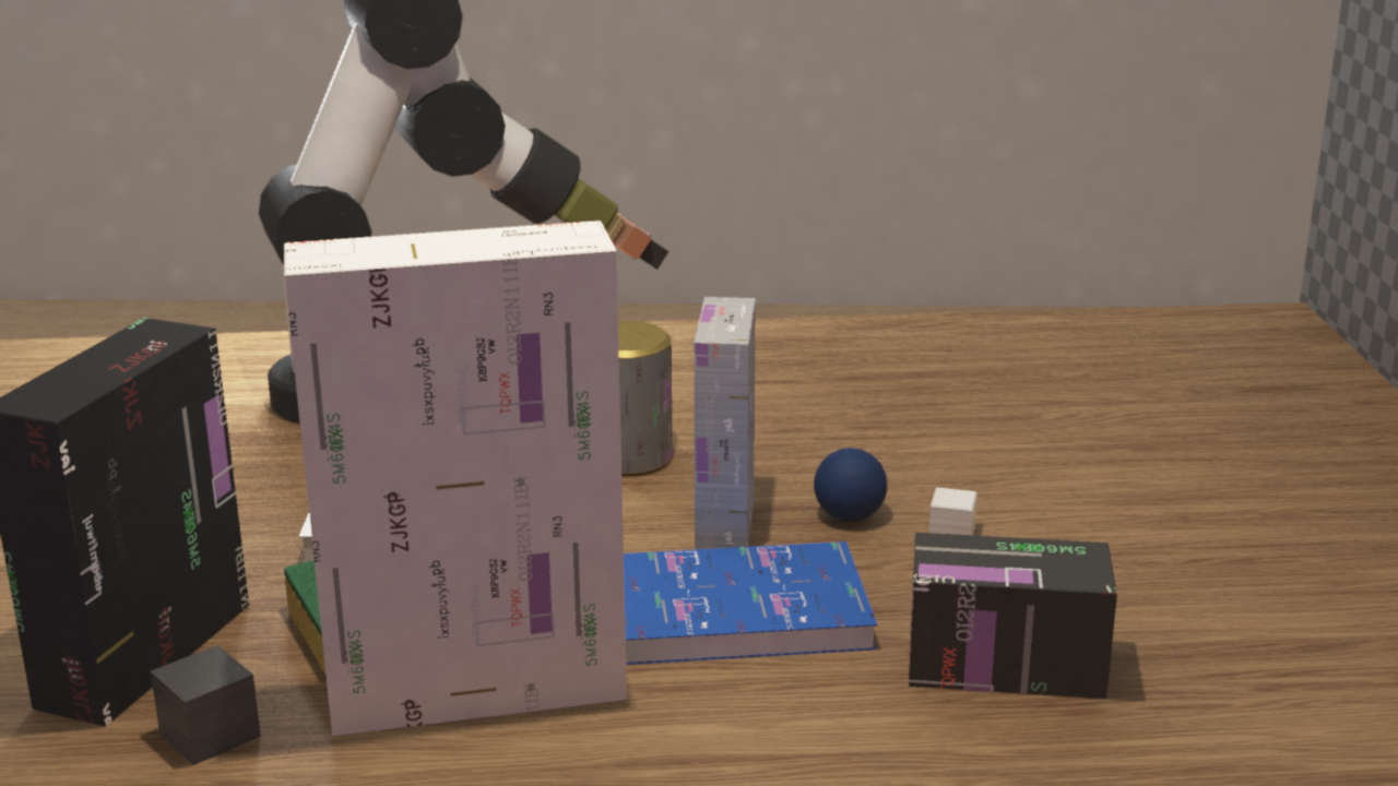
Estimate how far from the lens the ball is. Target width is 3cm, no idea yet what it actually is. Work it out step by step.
True size ≈ 5.5 cm
Edges: (814, 484), (887, 484)
Size in pixels = 887 - 814 = 73 px
Focal length ≈ 1780 px
Distance = focal length × true size / size in pixels = 1780 × 5.5 / 73 = 134.1 cm
